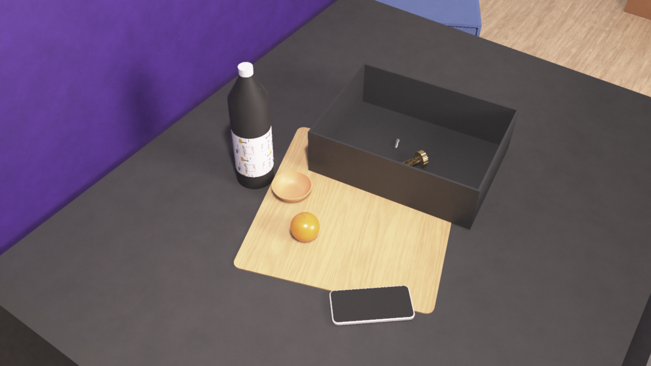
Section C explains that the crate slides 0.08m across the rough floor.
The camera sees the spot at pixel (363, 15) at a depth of 2.04m.
